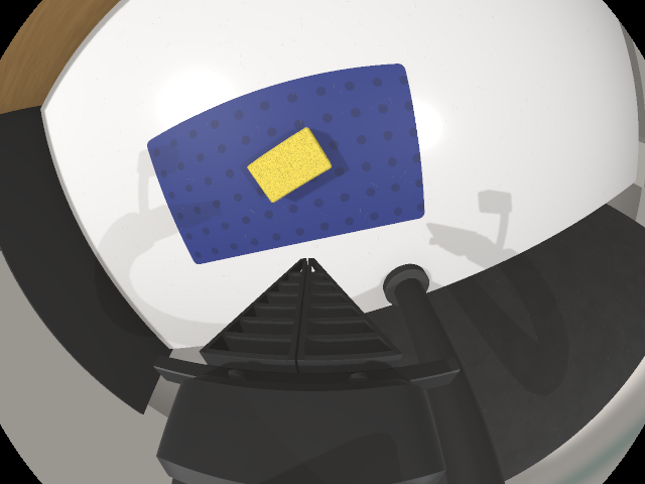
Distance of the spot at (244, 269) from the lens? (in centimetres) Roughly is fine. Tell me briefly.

Somewhere near 40 cm.

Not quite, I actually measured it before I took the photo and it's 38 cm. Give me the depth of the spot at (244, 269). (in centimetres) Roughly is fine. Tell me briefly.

From what you told me, 38 cm.

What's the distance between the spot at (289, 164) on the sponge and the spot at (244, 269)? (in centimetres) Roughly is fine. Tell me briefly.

It comes to 21 cm.

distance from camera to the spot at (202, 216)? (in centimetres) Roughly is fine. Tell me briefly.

33 cm.

